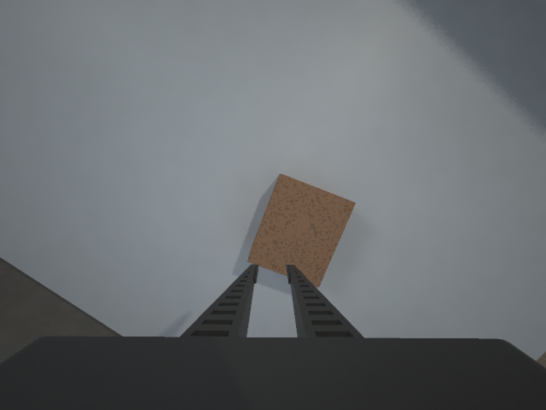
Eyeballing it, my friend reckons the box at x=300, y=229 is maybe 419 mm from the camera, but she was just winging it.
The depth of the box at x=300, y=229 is 317 mm.
